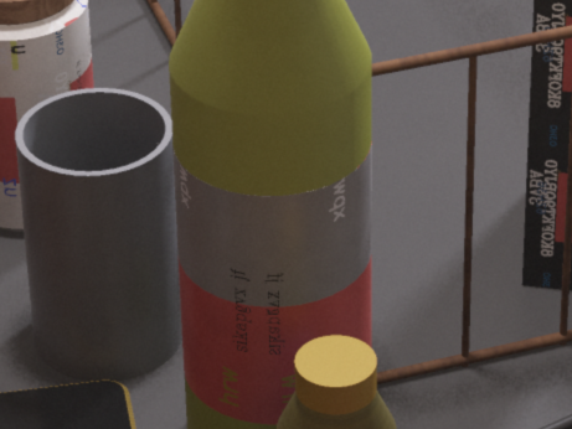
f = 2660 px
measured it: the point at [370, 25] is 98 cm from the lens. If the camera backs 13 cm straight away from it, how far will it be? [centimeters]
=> 111 cm
